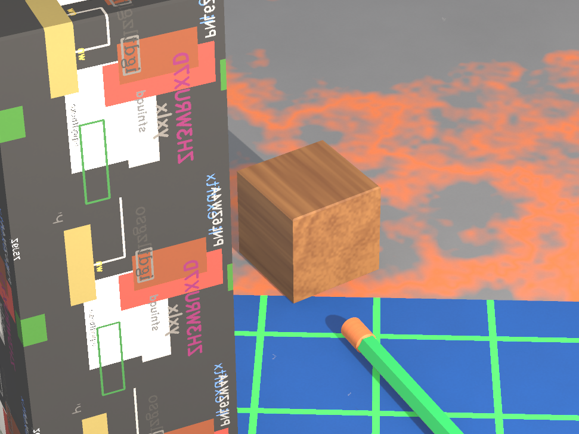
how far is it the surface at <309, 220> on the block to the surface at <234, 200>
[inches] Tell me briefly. 3.2 inches
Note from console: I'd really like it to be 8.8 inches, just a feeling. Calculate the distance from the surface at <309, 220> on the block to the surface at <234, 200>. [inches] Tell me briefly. About 3.2 inches apart.
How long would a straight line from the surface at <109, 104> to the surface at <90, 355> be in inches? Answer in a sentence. That's roughly 3.5 inches.
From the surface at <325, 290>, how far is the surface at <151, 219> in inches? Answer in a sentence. My estimate is 6.9 inches.
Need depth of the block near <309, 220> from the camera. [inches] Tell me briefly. Roughly 27.8 inches from the viewpoint.
